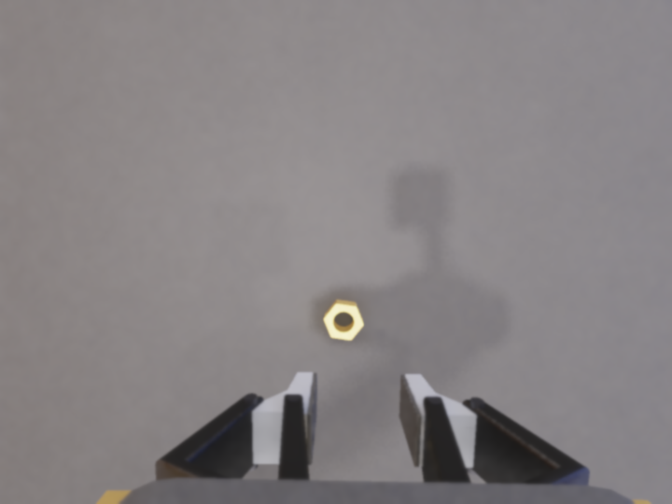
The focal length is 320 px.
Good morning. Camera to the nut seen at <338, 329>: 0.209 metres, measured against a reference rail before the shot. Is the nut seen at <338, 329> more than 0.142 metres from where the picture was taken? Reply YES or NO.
YES.
